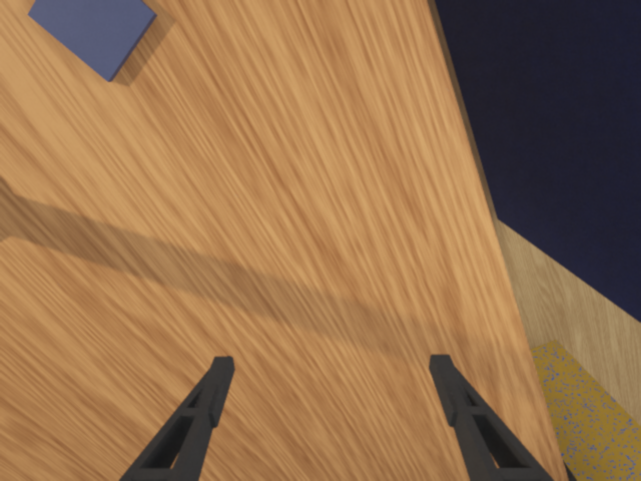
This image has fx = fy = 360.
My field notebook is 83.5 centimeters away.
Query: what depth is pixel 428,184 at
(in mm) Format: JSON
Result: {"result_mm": 325}
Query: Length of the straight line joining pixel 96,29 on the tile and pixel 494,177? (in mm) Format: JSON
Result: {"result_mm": 1062}
